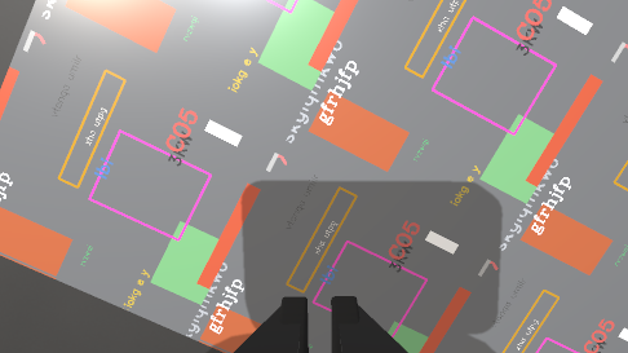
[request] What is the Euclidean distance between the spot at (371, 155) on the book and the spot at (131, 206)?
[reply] 7.3 centimetres
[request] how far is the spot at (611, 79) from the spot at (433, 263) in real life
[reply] 7.6 centimetres
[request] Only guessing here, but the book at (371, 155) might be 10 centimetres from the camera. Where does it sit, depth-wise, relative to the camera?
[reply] 15.6 centimetres
